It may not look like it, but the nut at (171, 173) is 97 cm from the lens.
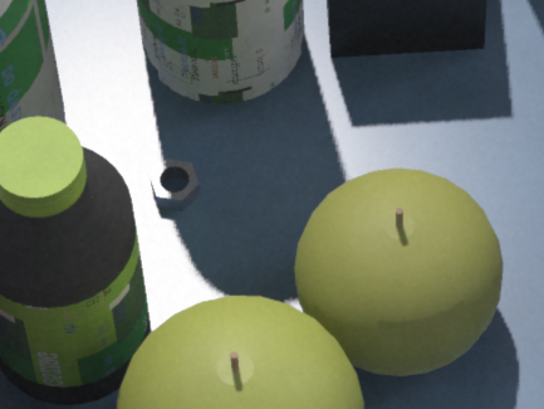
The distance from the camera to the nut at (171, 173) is 97 cm.
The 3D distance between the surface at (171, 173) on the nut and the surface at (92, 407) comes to 8.3 cm.
